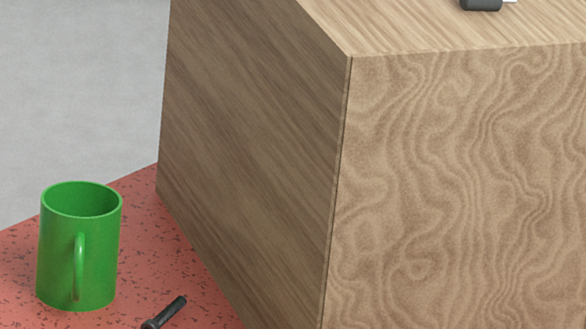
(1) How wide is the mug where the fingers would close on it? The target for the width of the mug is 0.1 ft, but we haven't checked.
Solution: 0.3 ft
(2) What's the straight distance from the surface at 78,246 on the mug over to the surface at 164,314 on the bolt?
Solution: 0.4 ft
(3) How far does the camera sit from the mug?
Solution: 7.7 ft
